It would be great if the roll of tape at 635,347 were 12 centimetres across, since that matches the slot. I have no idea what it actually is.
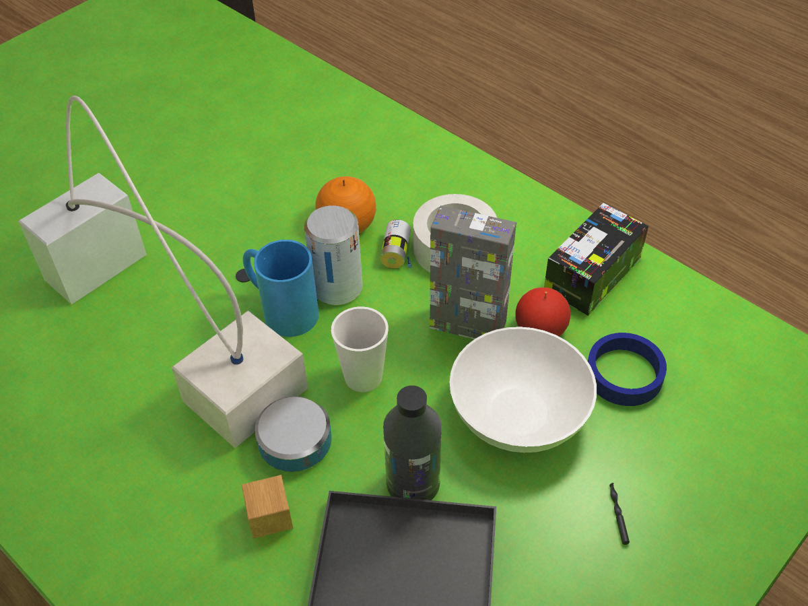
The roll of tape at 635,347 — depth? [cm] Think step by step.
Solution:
Real span: about 8.8 cm
Endpoints: (592, 369), (666, 369)
Span in pixels = 666 - 592 = 74 px
Focal length: about 970 px
Depth = focal length * real span / span in pixels = 970 * 8.8 / 74 = 115.4 cm
